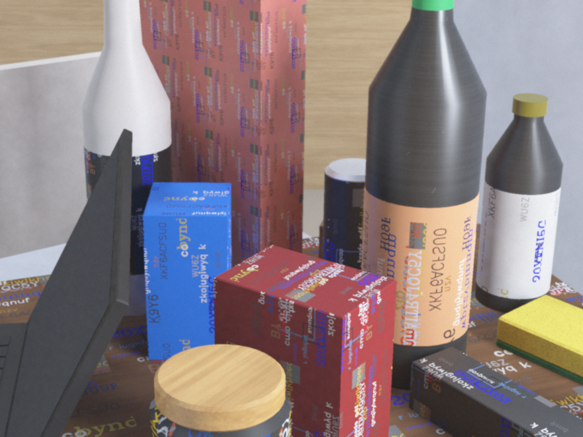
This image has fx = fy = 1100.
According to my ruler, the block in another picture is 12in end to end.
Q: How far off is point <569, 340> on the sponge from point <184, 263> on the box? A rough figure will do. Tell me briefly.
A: Somewhere around 12in.
